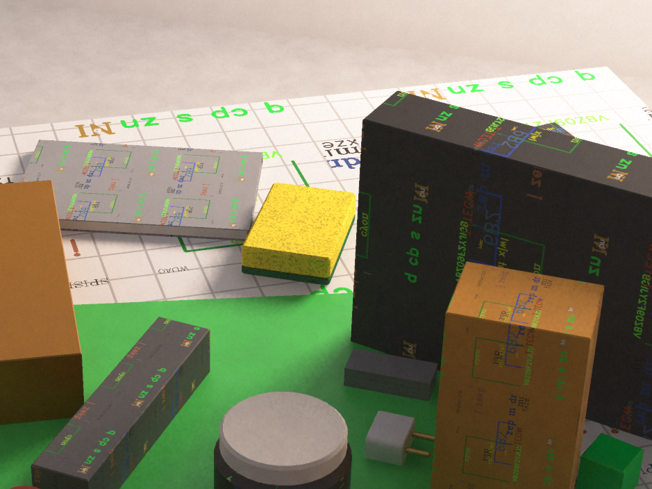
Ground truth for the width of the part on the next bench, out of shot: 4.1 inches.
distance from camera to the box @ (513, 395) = 41.9 inches
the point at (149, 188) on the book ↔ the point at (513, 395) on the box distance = 19.9 inches
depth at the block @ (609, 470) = 44.2 inches
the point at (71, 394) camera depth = 46.8 inches
